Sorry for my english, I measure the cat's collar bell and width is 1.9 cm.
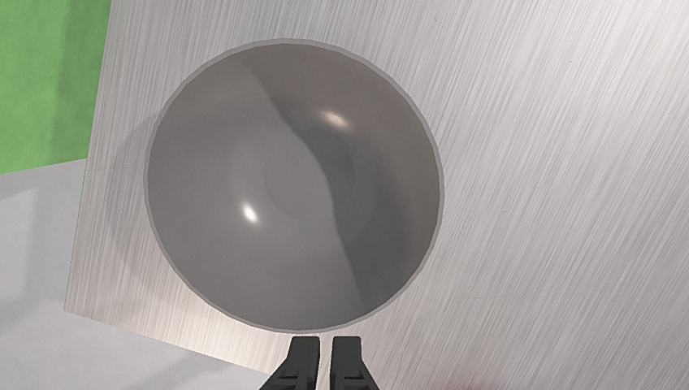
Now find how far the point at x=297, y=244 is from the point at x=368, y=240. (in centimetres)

Around 6.3 cm.

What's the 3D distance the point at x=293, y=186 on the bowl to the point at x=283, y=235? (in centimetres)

Just about 4.4 cm.

